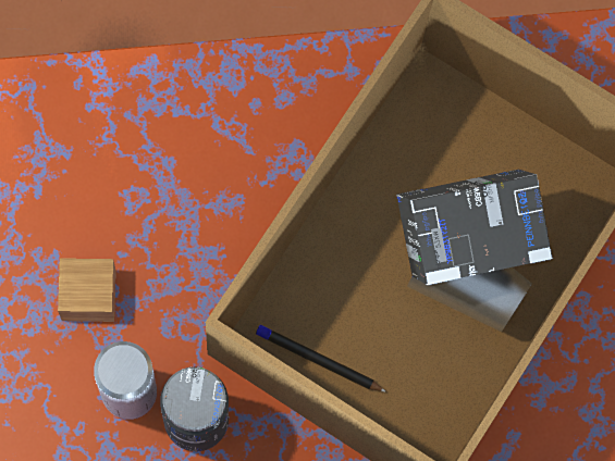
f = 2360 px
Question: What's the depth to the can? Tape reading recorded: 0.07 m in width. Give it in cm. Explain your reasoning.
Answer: Physical size = 7.0 cm (your figure)
Opposite edges: (99, 389), (152, 371)
Size in pixels = sqrt((152 - 99)^2 + (389 - 371)^2) = 56 px
Depth = focal length * physical size / size in pixels = 2360 * 7.0 / 56 = 295.0 cm
